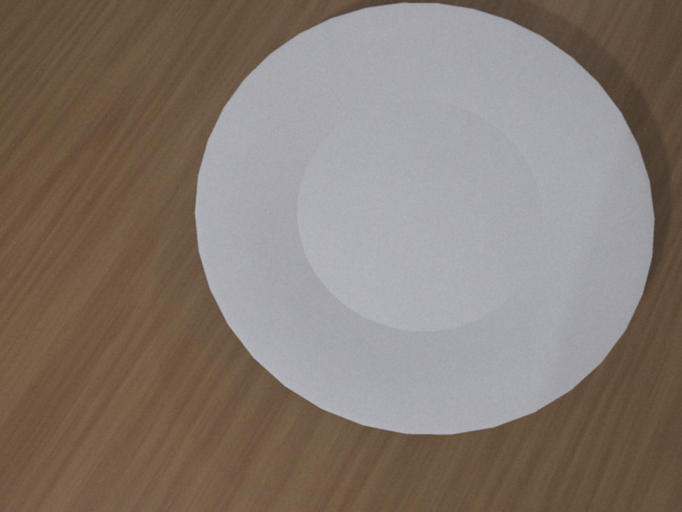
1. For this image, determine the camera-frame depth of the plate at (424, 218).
26.1 centimeters
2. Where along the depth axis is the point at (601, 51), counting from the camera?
28.7 centimeters
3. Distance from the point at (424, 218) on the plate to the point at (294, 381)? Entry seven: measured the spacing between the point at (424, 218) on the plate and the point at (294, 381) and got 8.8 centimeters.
8.8 centimeters
